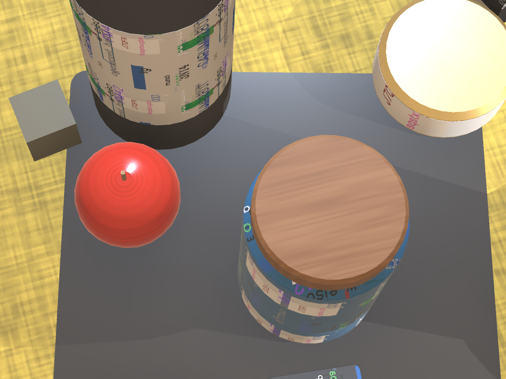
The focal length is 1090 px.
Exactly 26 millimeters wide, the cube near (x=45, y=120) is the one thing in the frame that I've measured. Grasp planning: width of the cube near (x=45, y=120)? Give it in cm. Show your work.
Actual size = 2.6 cm, as given
Answer: 2.6 cm
